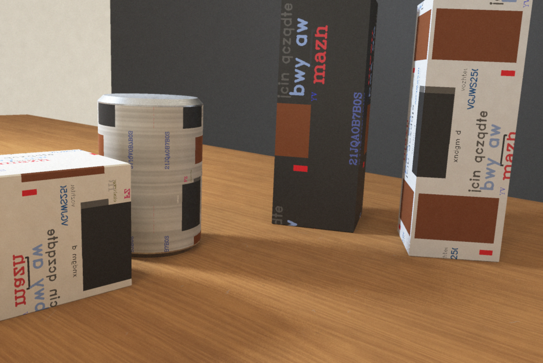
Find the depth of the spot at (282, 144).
The scene depth at the spot at (282, 144) is 0.471 m.
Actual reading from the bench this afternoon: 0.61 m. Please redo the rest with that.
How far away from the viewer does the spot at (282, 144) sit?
Seen from the camera, the spot at (282, 144) lies at a depth of 0.61 m.
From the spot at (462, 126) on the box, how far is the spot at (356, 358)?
A straight line from the spot at (462, 126) on the box to the spot at (356, 358) would be 0.262 m long.
